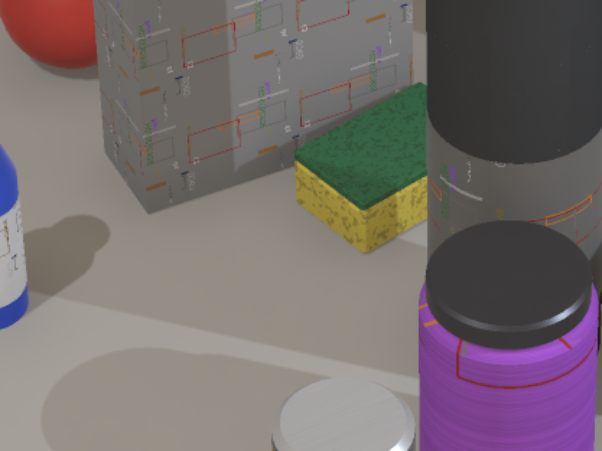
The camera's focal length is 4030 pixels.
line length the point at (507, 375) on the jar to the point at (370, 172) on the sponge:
0.25 m.
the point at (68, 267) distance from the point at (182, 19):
0.15 m.
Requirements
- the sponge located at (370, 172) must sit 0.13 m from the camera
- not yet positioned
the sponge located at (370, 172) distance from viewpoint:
2.1 m.
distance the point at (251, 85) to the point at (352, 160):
0.07 m.
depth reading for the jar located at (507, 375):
1.88 m.
